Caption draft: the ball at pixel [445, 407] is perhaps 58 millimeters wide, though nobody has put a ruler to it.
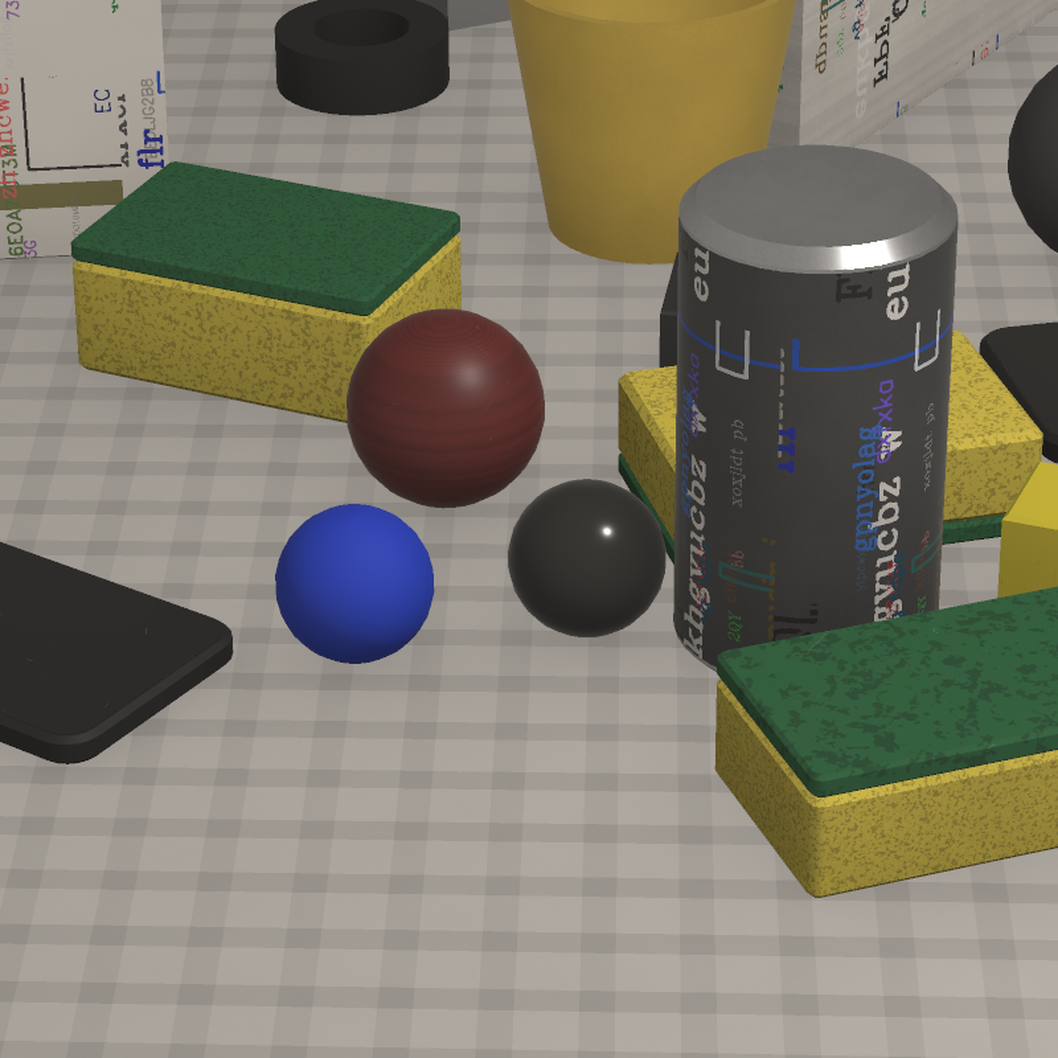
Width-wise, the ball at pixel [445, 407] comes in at 52 millimeters.
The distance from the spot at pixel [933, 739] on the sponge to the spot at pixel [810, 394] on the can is 91 millimeters.
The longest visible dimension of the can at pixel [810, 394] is 118 millimeters.
